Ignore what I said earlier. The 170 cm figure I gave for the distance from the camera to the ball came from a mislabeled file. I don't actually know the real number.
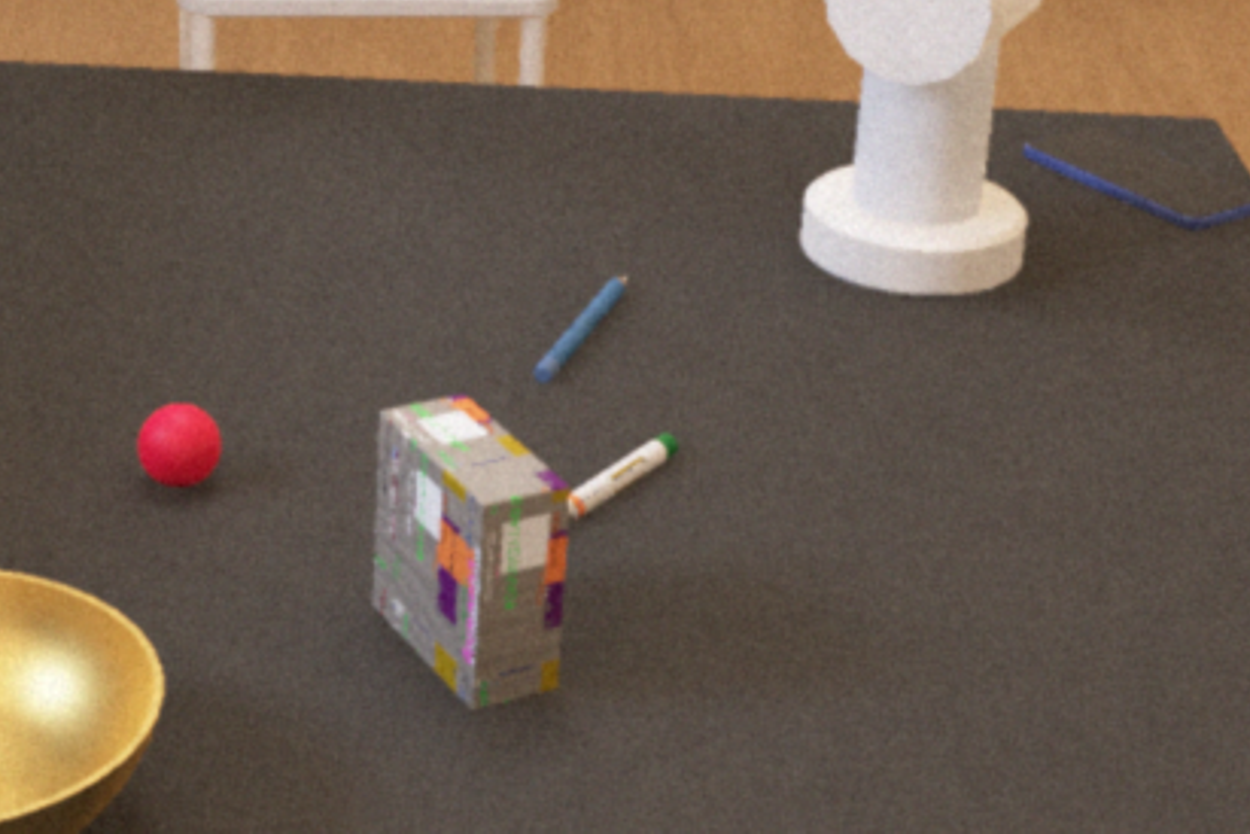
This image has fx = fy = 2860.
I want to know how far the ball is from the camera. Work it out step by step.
Physical size ≈ 3.7 cm
Opposite edges: (151, 474), (207, 418)
Size in the image = √((207 − 151)² + (474 − 418)²) = 79 px
Depth = focal length × physical size / size in the image = 2860 × 3.7 / 79 = 133.9 cm
